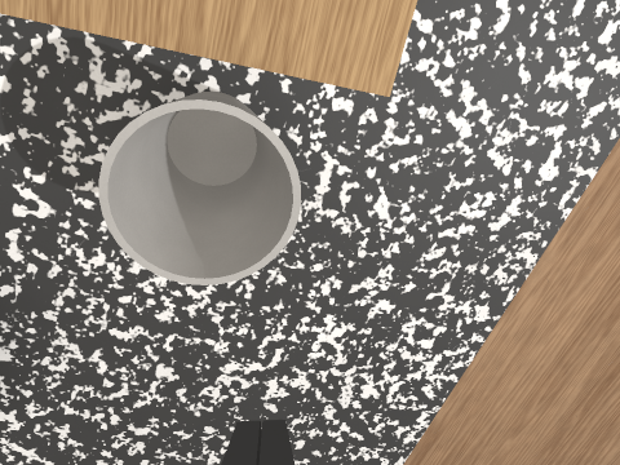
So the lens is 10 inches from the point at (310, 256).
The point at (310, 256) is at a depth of 10 inches.
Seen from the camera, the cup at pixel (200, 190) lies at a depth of 9 inches.
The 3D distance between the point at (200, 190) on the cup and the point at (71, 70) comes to 3 inches.
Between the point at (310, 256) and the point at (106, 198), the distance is 5 inches.
